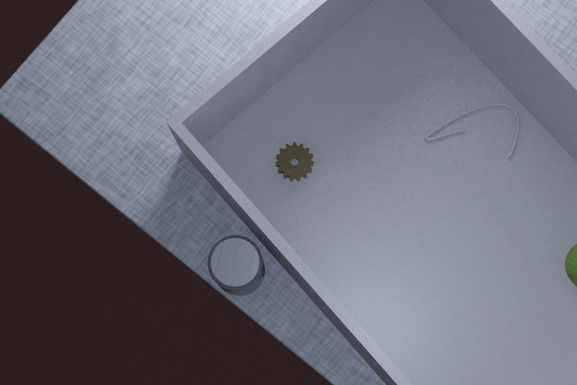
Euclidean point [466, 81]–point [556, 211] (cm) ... 21.1
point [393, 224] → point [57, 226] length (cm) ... 114.2
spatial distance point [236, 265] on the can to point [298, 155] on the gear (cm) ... 19.9
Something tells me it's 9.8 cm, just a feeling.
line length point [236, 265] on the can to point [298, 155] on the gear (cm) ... 19.9
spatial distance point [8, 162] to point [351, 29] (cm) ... 117.7
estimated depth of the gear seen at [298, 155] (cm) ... 127.7
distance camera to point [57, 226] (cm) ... 220.7
